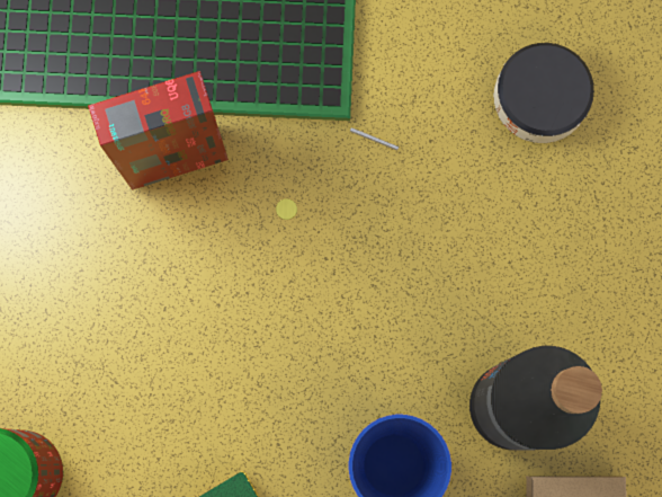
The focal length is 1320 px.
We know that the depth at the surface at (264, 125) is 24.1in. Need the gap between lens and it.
24.1in

